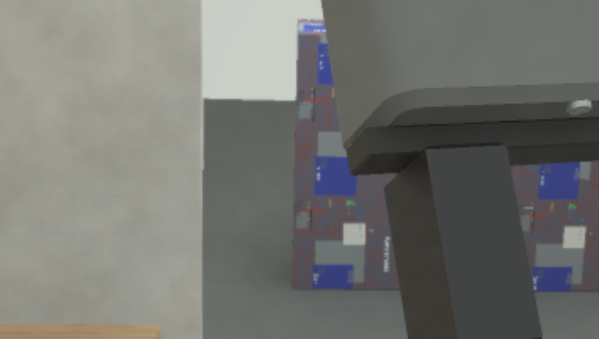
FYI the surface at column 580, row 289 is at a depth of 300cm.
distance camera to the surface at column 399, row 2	23cm
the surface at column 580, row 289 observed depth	300cm
